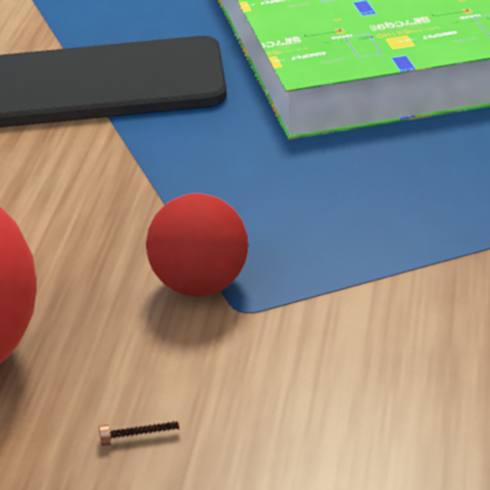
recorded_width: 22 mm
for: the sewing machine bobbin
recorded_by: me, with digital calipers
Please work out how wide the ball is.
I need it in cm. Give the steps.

Distance: about 61.0 cm
Endpoints: (146, 244), (247, 244)
Size in pixels = 247 - 146 = 101 px
Focal length: about 1480 px
Real size = distance * size in pixels / focal length = 61.0 * 101 / 1480 = 4.2 cm
